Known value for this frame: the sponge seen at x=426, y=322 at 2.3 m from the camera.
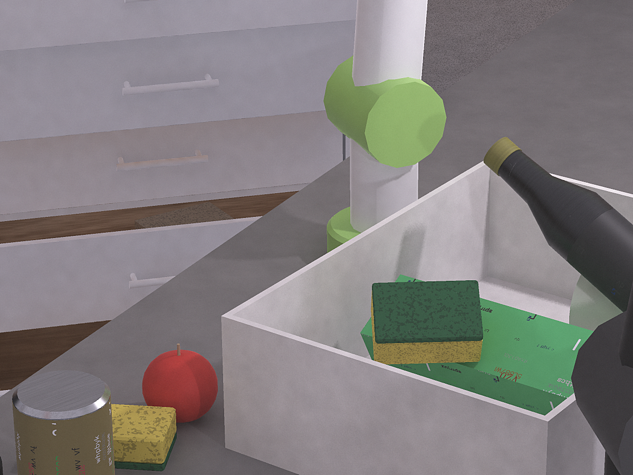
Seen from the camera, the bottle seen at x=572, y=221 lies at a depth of 2.4 m.
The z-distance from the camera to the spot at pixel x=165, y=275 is 4.2 m.
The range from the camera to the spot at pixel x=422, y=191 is 3 m.
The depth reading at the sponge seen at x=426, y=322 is 2.3 m.
